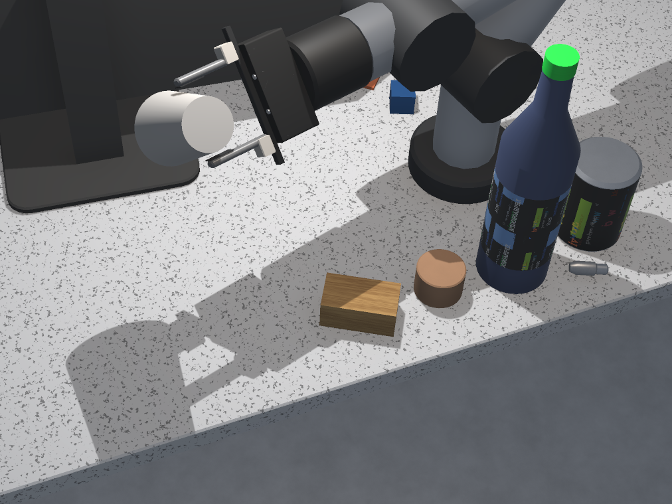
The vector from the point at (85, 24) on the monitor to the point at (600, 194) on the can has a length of 55 cm.
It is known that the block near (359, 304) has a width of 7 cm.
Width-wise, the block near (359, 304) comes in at 7 cm.
